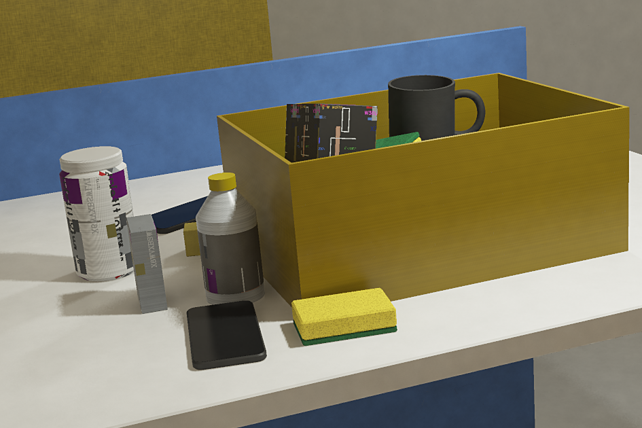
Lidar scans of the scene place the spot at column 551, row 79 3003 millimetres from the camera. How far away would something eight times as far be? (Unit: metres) 24.024 m
